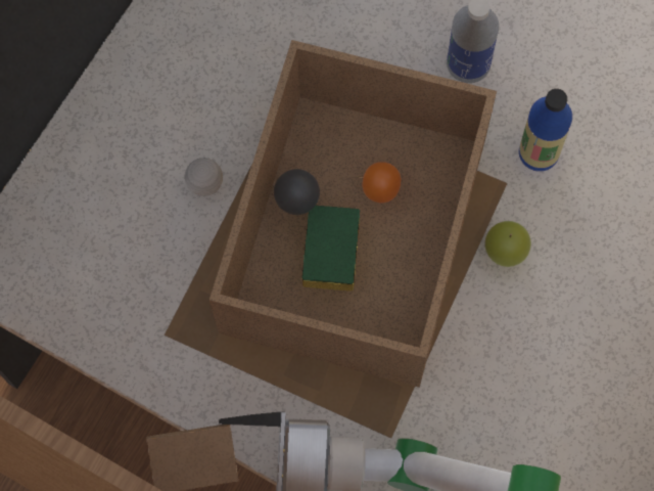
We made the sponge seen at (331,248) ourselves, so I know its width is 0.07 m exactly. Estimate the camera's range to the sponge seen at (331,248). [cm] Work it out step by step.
True span = 7.0 cm (from the question)
Opposite edges: (305, 245), (355, 250)
Span in pixels = sqrt((355 - 305)^2 + (250 - 245)^2) = 50 px
Focal length ≈ 1510 px
Distance from the camera = focal length * true span / span in pixels = 1510 * 7.0 / 50 = 211.4 cm
